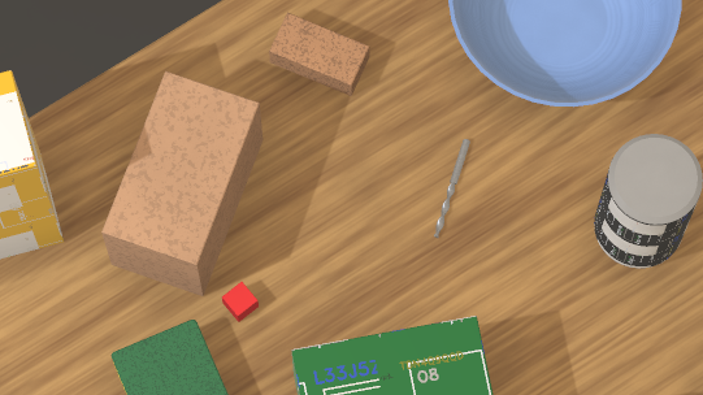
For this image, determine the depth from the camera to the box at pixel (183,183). Around 1.95 metres
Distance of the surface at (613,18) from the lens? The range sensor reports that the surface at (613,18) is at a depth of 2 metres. 2 metres
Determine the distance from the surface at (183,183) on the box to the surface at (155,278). Around 0.09 metres
